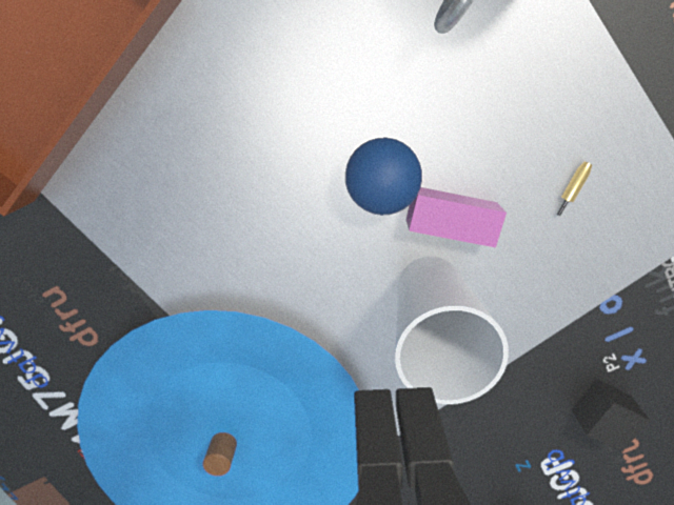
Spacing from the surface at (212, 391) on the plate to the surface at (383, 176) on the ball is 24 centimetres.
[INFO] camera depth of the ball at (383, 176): 34.3 centimetres
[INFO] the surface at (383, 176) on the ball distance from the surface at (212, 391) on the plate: 24 centimetres
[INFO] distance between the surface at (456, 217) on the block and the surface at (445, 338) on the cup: 8.7 centimetres
